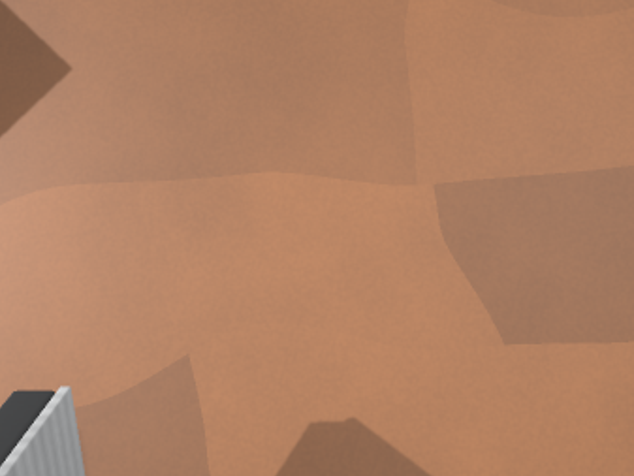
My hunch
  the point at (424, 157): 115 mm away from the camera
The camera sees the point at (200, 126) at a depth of 157 mm.
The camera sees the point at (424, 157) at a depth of 151 mm.
